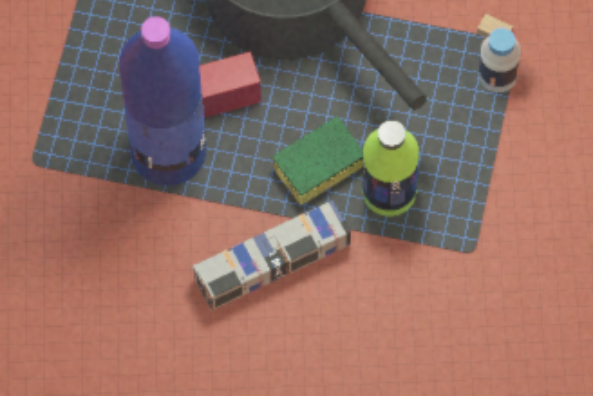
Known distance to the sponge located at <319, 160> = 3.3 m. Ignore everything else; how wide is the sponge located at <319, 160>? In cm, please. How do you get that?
Depth = 330.0 cm (your figure)
Opposite edges: (303, 136), (333, 183)
Span in the image = √((333 − 303)² + (183 − 136)²) = 56 px
Focal length ≈ 3180 px
Physical span = depth × span in the image ÷ focal length = 330.0 × 56 ÷ 3180 = 5.8 cm
